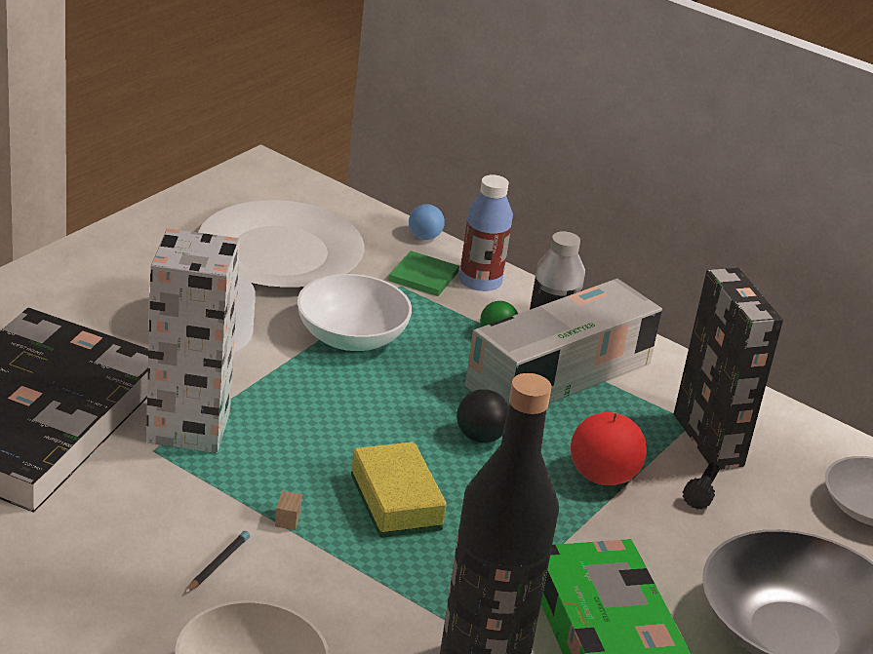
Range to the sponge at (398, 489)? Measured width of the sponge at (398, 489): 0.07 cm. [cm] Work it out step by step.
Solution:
0.07 cm can't be right, so I'll go by the picture.
True size ≈ 7.0 cm
Endpoints: (365, 504), (431, 474)
Size in the image = √((431 − 365)² + (504 − 474)²) = 72 px
Focal length ≈ 1750 px
Depth = focal length × true size / size in the image = 1750 × 7.0 / 72 = 170.1 cm
